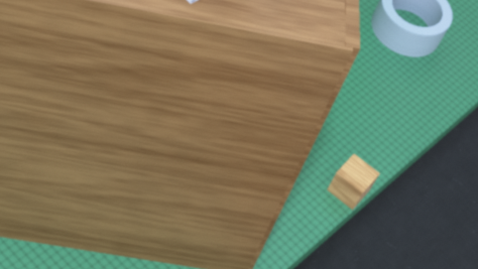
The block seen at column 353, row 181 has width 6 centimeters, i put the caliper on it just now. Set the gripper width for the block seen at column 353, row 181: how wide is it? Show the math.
Actual size ~ 6.0 cm (your figure)
No estimate is needed, so the answer is 6.0 cm.
